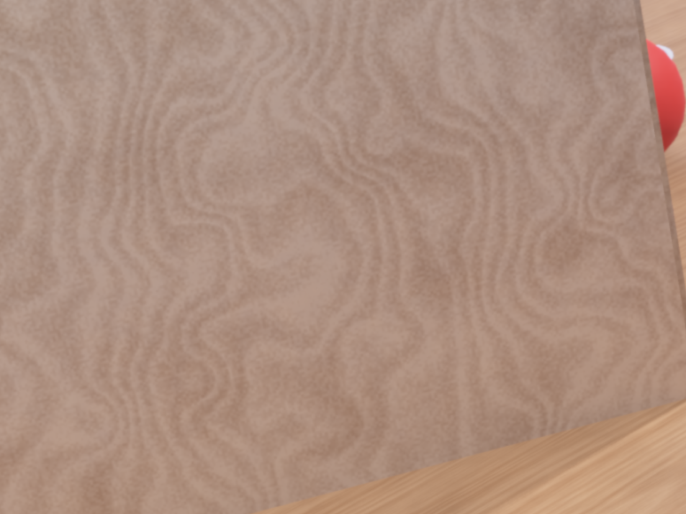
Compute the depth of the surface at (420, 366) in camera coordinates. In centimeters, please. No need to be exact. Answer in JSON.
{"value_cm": 73}
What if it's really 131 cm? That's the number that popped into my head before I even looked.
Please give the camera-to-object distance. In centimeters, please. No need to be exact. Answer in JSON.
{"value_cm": 73}
